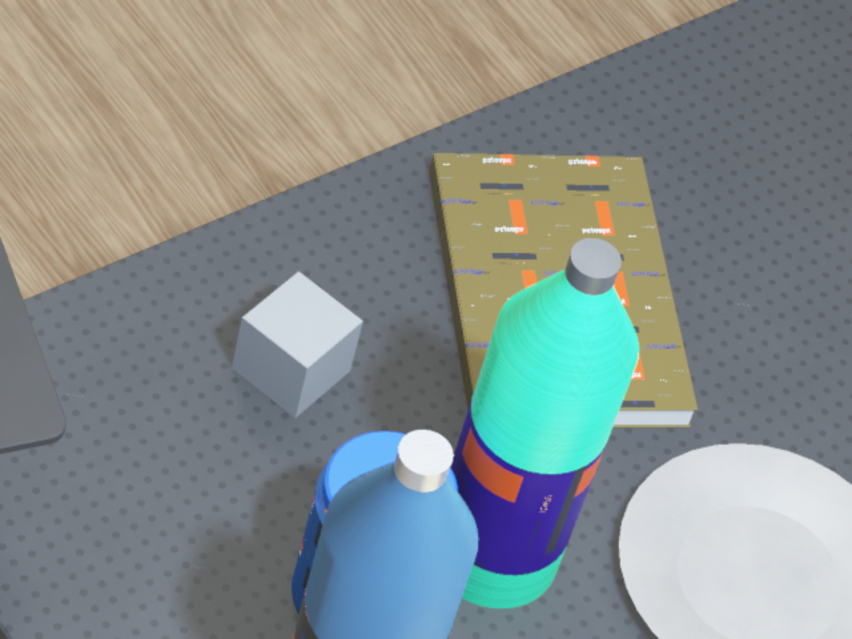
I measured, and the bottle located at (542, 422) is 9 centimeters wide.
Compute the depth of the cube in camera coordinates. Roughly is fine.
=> 205 centimeters from the camera.
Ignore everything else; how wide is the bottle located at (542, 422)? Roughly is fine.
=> I'll go with the given 9 centimeters.
